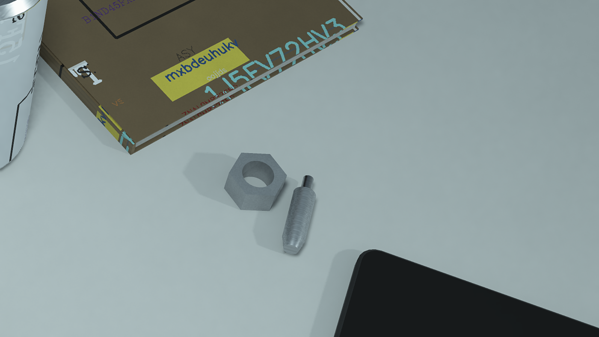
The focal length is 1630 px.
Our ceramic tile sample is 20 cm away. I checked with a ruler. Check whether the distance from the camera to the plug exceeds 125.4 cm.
nope
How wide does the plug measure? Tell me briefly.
Somewhere near 1.1 cm.
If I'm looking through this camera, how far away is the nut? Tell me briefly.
Approximately 82 cm.
